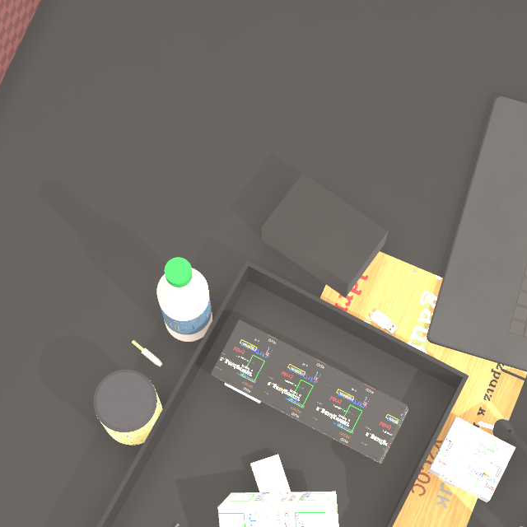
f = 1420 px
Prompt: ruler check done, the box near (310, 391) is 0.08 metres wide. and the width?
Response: 0.08 metres

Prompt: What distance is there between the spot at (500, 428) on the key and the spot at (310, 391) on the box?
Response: 0.28 metres

